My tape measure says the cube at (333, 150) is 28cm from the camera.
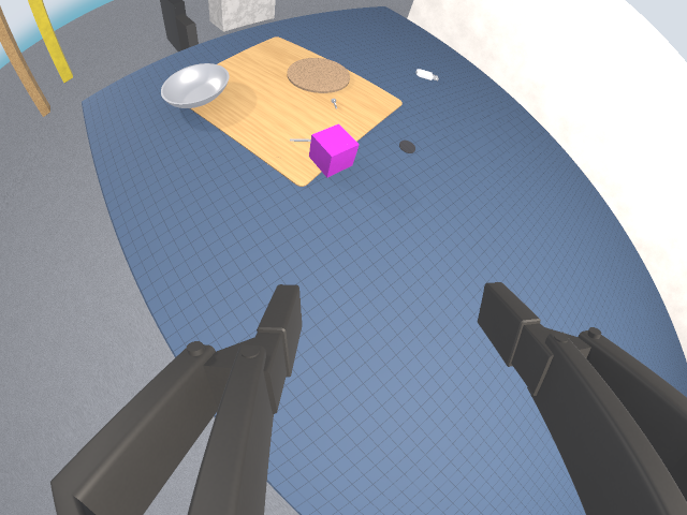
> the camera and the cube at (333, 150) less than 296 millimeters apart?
yes
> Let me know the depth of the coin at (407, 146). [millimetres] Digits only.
348
